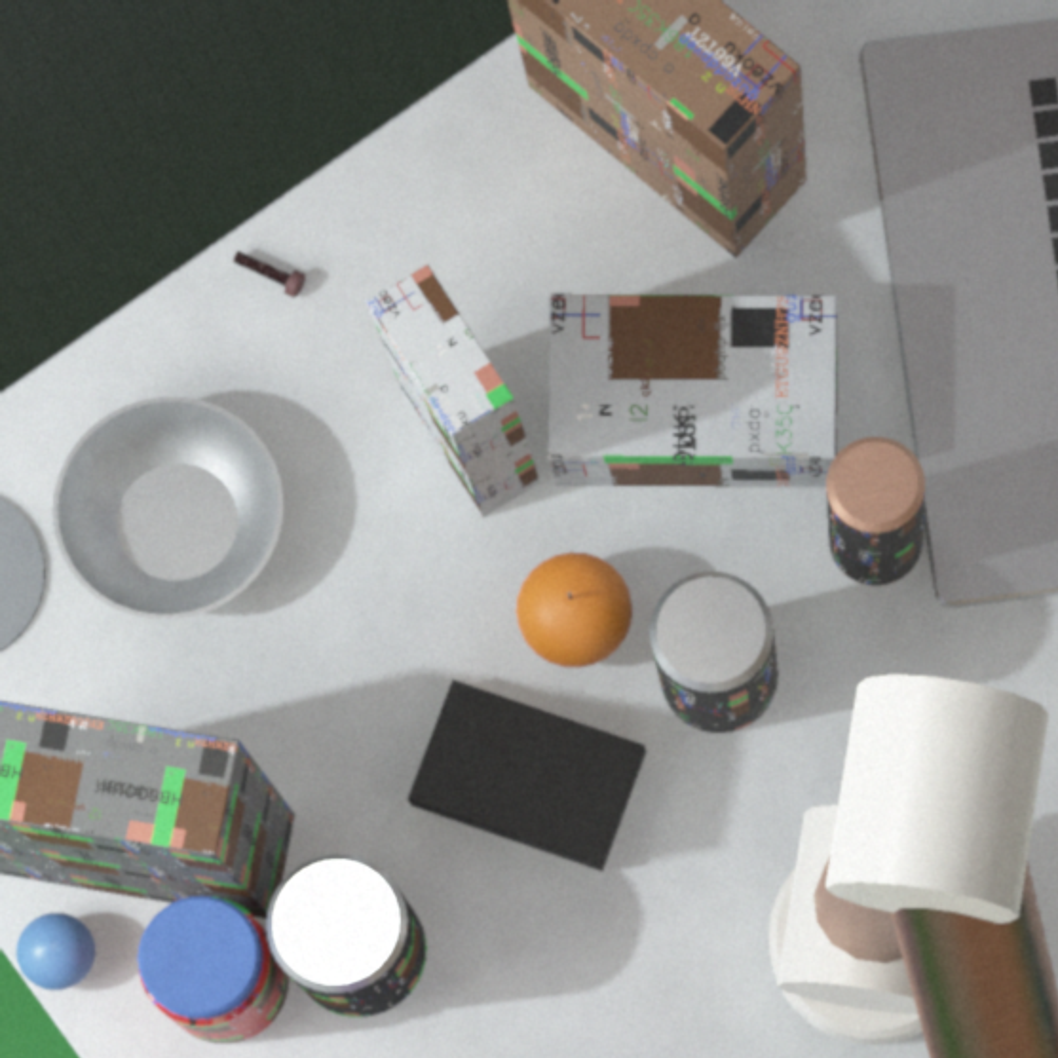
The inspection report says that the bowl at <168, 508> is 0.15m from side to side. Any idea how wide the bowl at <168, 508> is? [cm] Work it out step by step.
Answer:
Actual size = 15.0 cm (your figure)
No estimate is needed, so the answer is 15.0 cm.
